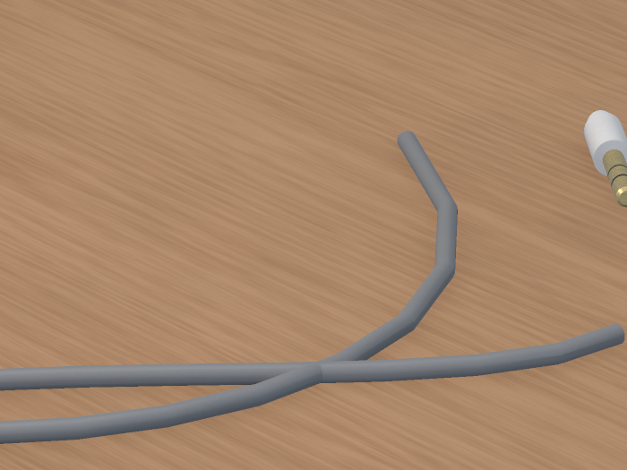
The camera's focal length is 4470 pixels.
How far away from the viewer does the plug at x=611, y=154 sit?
128.1 cm.
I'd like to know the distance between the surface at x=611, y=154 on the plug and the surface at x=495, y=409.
16.1 cm.
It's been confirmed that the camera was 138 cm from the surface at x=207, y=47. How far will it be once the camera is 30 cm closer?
108 cm.
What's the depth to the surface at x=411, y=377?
115.4 cm.
